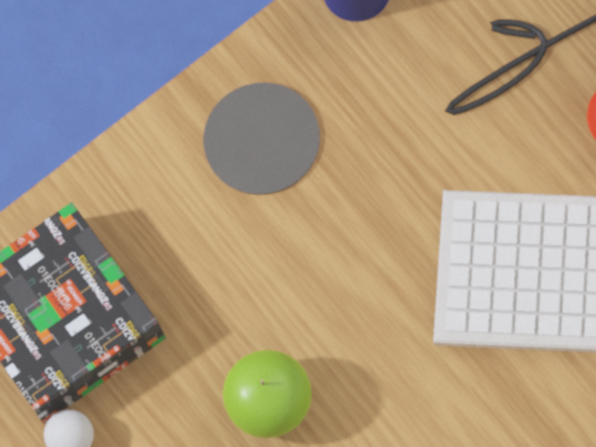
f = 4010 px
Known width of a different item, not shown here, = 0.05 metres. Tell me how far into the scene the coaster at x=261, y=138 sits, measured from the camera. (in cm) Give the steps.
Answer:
Real span ≈ 9.6 cm
Endpoints: (204, 138), (319, 138)
Span in the image = 319 - 204 = 115 px
Distance from the camera = focal length × real span / span in the image = 4010 × 9.6 / 115 = 334.7 cm
